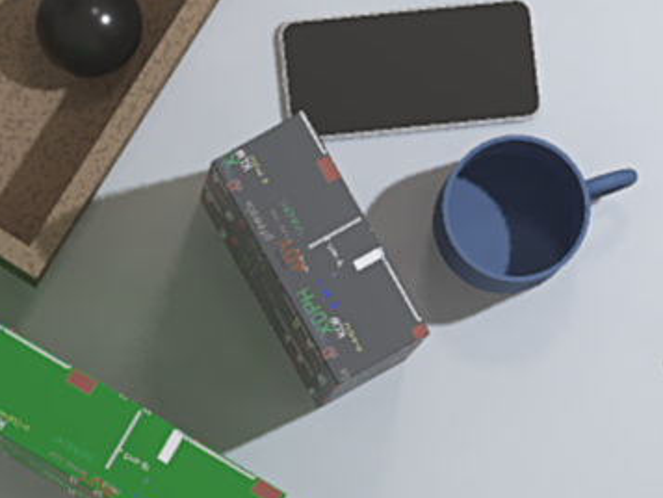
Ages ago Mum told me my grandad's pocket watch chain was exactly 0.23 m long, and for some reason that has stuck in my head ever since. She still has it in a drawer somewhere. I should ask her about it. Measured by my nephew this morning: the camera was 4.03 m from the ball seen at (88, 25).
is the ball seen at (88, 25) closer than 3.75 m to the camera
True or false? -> false
